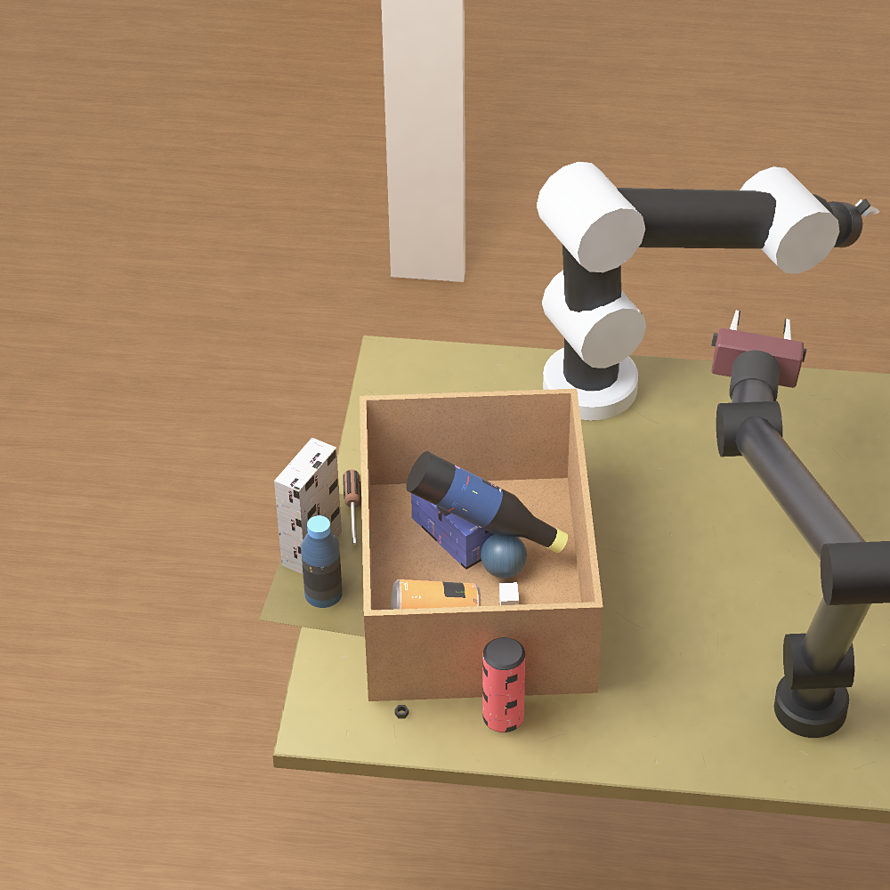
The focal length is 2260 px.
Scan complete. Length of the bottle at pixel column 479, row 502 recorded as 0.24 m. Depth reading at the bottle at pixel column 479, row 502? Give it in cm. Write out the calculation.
Real span = 24.0 cm, as given
Endpoints: (412, 468), (564, 544)
Span in pixels = √((564 − 412)² + (544 − 468)²) = 170 px
Distance from the camera = focal length × real span ÷ span in pixels = 2260 × 24.0 ÷ 170 = 319.1 cm
